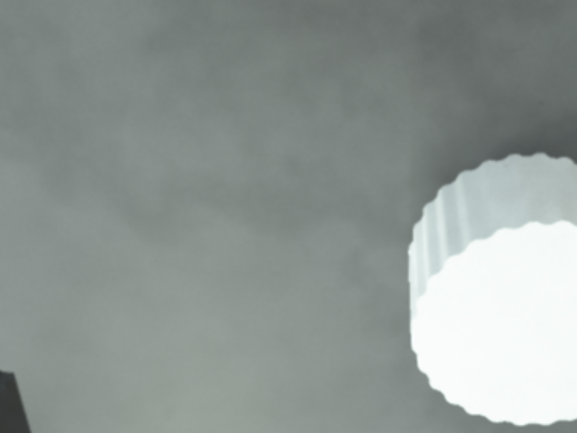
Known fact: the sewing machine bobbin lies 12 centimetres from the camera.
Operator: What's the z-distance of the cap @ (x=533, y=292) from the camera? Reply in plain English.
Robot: The cap @ (x=533, y=292) is at a depth of 17 centimetres.
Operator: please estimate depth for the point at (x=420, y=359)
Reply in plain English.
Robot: The range from the camera to the point at (x=420, y=359) is 19 centimetres.
